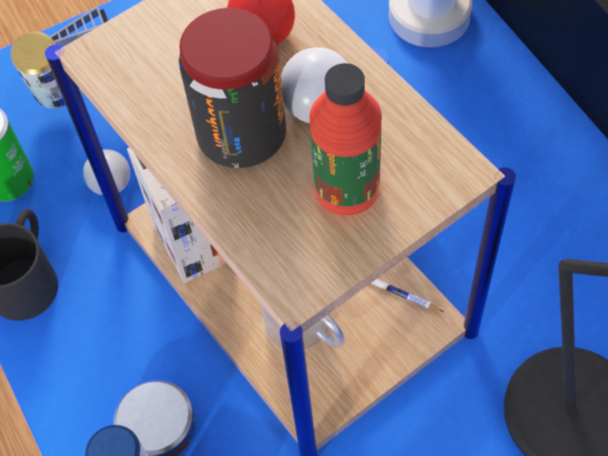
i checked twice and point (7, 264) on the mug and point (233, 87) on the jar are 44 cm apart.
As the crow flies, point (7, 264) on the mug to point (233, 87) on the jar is 44 cm.
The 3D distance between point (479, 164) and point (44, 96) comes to 48.8 cm.
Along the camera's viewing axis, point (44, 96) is 102.5 cm out.
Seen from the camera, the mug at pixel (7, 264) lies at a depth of 100.1 cm.
